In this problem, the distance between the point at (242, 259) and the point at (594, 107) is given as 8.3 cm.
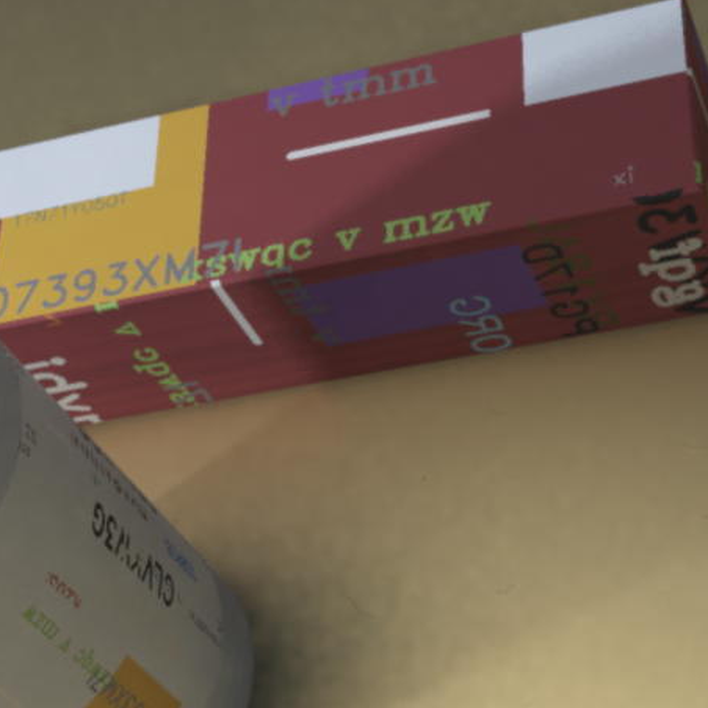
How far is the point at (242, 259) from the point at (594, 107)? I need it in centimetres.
8.3 cm

